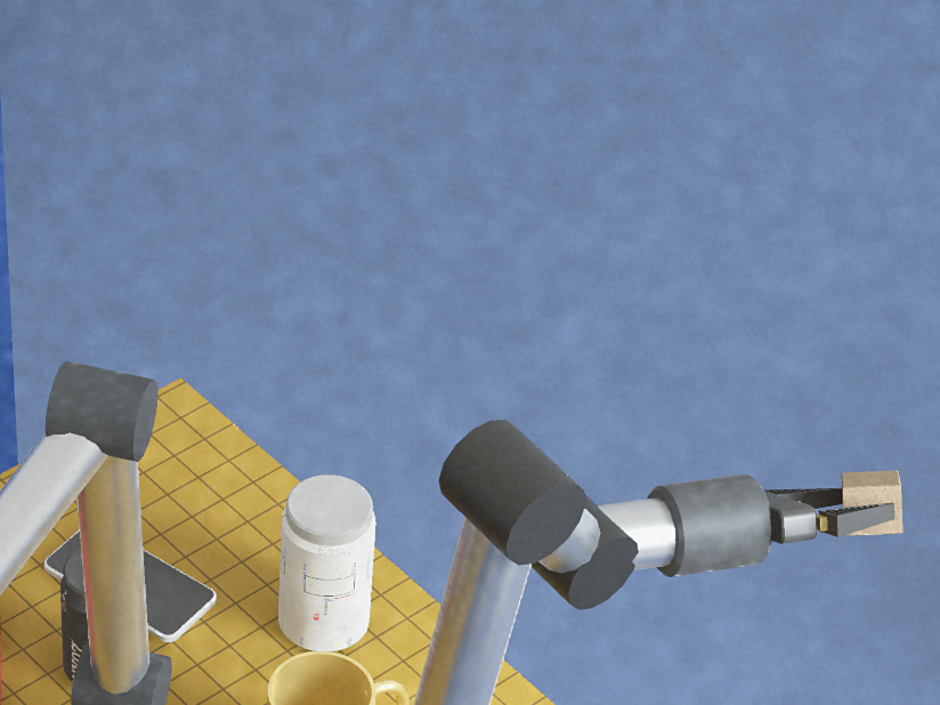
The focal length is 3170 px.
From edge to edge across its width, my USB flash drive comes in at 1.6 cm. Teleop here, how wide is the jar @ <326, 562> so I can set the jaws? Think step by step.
Depth ≈ 260.2 cm
Endpoints: (281, 561), (372, 564)
Span in pixels = √((372 - 281)² + (564 - 561)²) = 91 px
Physical span = depth · span in pixels / focal length = 260.2 · 91 / 3170 = 7.5 cm
